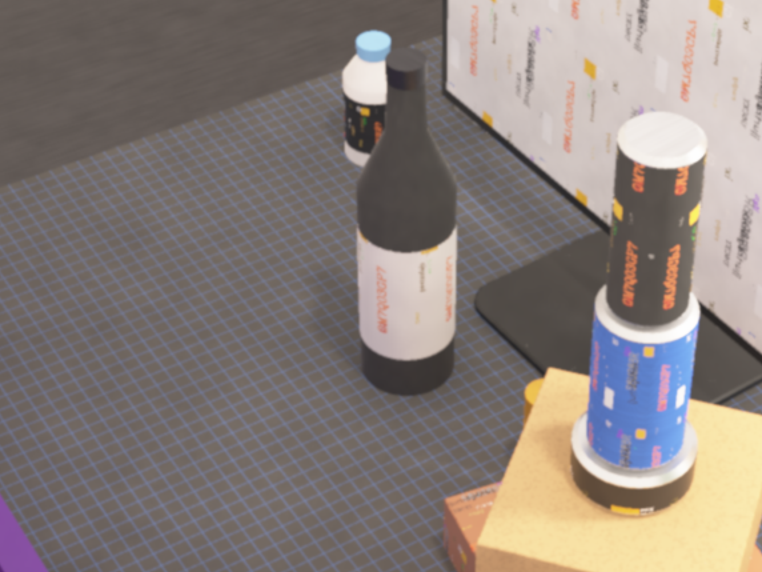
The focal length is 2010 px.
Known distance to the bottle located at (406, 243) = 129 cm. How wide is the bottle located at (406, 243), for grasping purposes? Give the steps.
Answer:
Distance ≈ 129.0 cm (given)
Opposite edges: (357, 221), (456, 221)
Size in pixels = 456 − 357 = 99 px
True size = distance × size in pixels / focal length = 129.0 × 99 / 2010 = 6.4 cm
